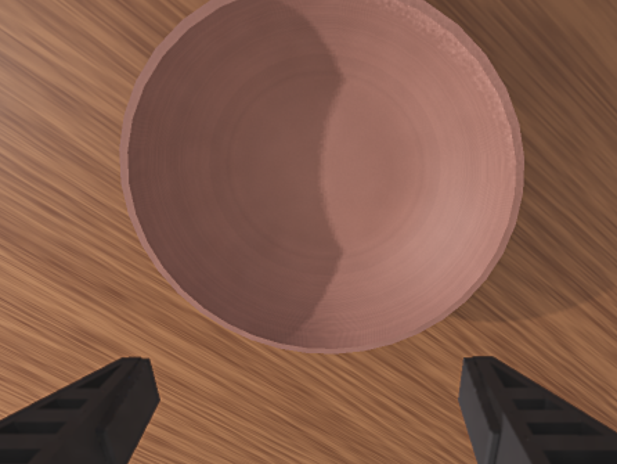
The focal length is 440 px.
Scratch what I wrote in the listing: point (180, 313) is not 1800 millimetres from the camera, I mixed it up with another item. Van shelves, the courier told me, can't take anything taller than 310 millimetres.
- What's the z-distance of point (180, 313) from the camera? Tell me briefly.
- The camera is 247 millimetres from point (180, 313).
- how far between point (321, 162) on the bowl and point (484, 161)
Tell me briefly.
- My estimate is 69 millimetres.
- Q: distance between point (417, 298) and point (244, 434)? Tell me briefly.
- Close to 167 millimetres.
